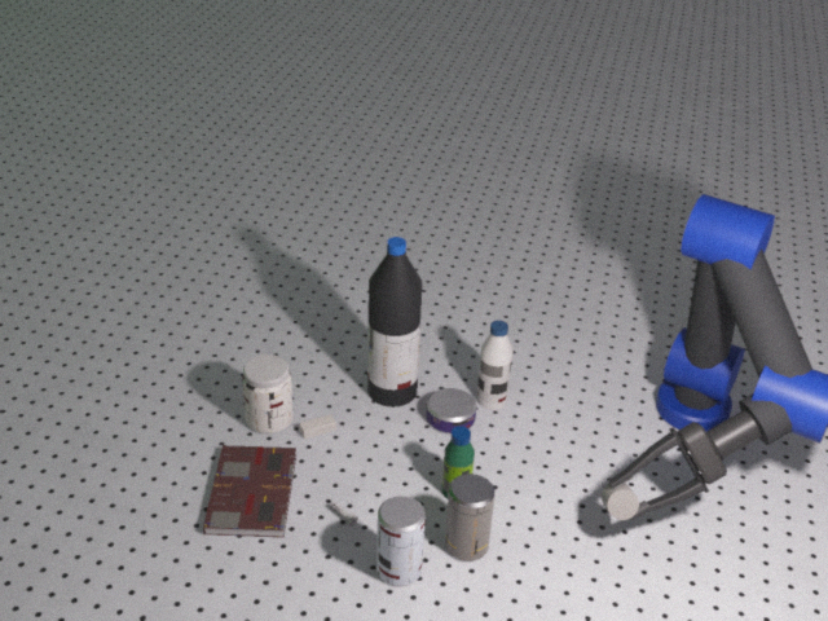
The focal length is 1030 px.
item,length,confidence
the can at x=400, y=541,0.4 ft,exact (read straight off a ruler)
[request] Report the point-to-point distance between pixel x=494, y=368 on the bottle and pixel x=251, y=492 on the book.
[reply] 1.4 ft
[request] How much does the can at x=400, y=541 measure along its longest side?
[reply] 0.4 ft
